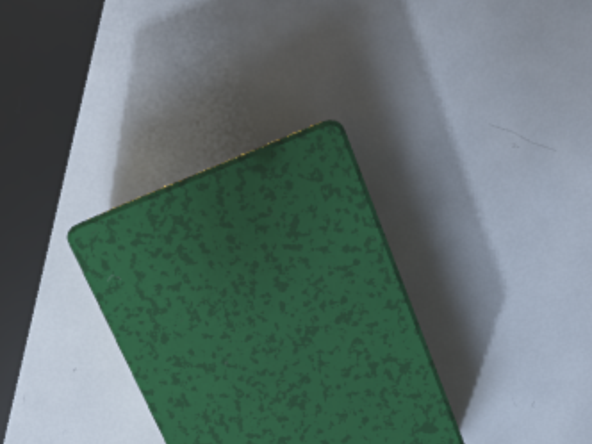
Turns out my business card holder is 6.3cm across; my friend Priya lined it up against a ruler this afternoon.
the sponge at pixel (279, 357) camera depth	15cm
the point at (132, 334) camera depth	15cm
